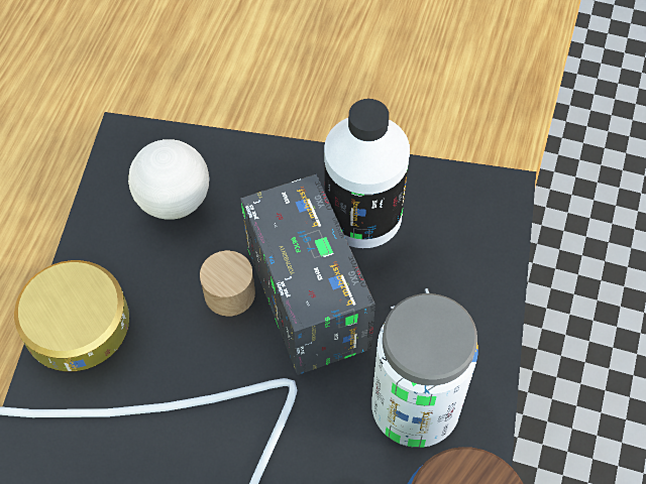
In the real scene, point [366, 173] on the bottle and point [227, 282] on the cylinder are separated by 14 cm, point to point.
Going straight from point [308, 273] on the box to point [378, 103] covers 14 cm.
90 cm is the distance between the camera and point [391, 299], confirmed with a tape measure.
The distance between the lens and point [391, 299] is 90 cm.
